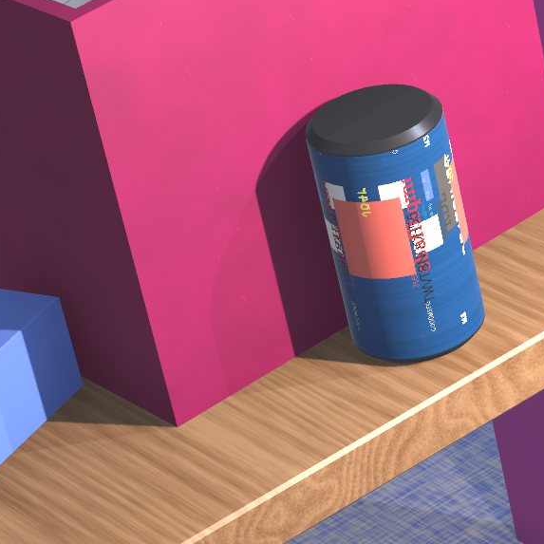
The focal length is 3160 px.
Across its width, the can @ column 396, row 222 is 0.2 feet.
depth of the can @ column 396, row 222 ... 4.5 feet
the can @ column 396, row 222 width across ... 0.2 feet
